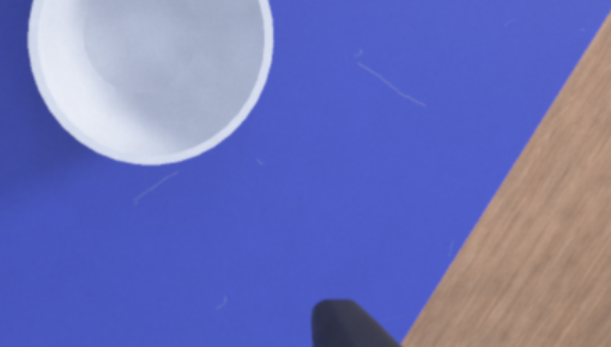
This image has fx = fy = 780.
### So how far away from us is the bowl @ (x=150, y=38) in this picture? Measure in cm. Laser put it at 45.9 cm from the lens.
45.9 cm

